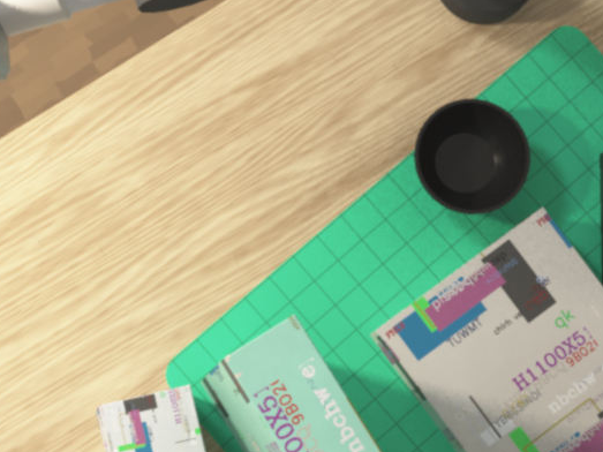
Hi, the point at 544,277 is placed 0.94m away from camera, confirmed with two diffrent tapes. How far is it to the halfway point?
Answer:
0.47m
